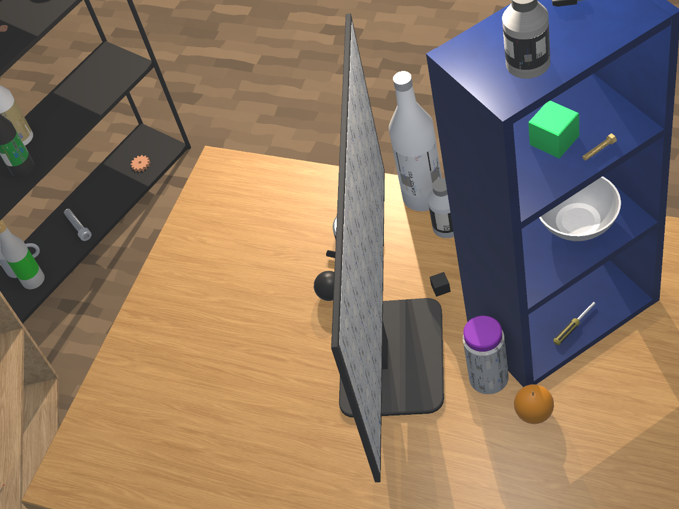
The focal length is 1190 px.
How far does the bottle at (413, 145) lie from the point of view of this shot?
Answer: 2.01 meters
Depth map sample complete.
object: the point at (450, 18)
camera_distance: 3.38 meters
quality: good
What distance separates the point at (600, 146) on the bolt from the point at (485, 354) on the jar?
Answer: 0.38 meters
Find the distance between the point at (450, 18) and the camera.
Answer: 3.38 meters
